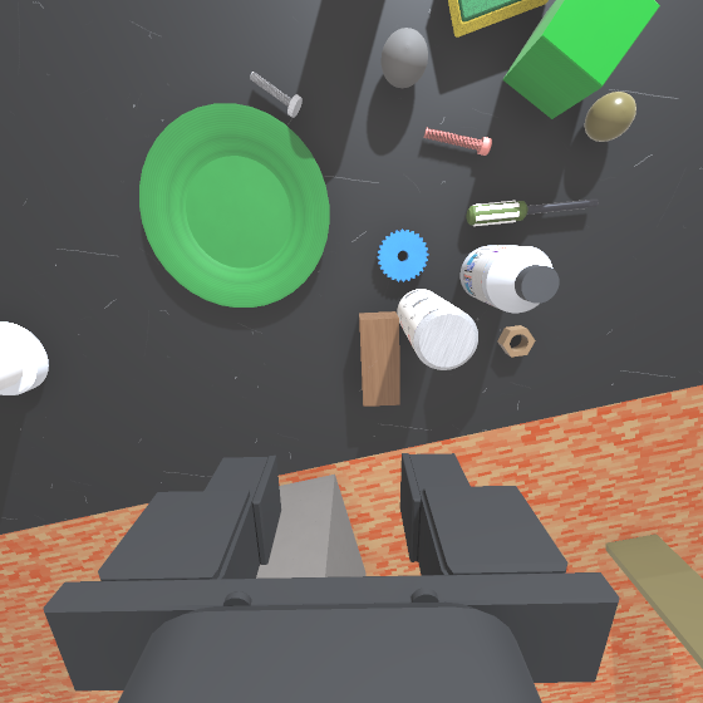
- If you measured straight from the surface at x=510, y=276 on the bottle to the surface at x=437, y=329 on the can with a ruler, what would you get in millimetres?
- 83 millimetres
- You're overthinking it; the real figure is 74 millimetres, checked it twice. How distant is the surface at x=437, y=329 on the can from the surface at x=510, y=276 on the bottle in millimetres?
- 74 millimetres
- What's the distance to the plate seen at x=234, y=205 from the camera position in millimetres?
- 338 millimetres
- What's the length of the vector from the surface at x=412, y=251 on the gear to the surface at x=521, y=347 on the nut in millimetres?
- 155 millimetres
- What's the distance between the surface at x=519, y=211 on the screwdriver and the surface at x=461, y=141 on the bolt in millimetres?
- 82 millimetres
